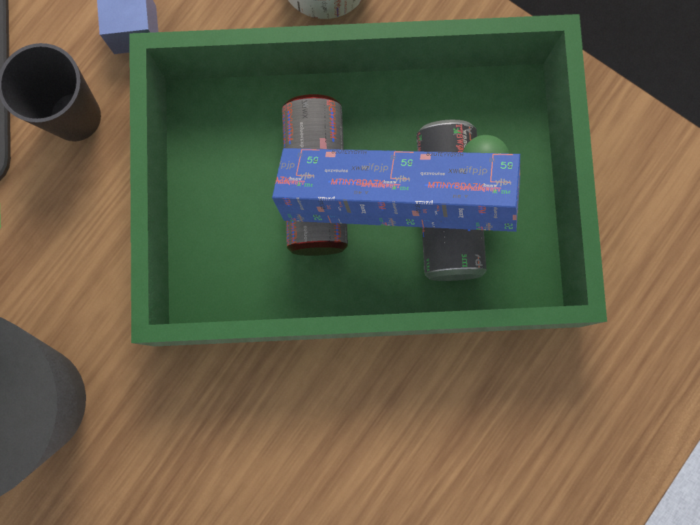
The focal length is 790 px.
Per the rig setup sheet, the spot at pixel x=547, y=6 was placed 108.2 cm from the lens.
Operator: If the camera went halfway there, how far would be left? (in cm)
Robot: 54.1 cm.
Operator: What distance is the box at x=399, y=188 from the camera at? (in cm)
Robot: 49.2 cm.
